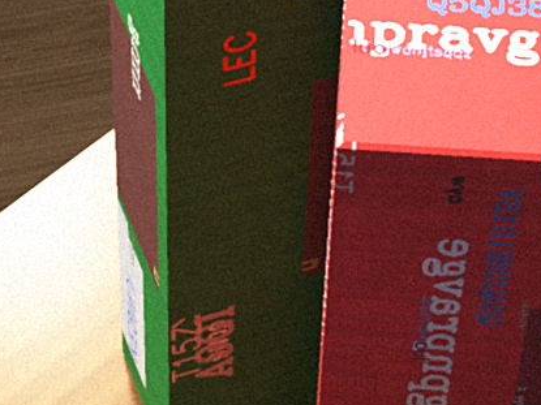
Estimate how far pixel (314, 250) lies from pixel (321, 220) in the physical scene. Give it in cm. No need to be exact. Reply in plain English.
That's roughly 1 cm.
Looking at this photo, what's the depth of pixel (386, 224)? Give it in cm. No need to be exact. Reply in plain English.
The depth is 43 cm.
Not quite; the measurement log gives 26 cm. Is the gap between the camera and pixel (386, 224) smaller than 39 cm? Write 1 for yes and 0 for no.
1
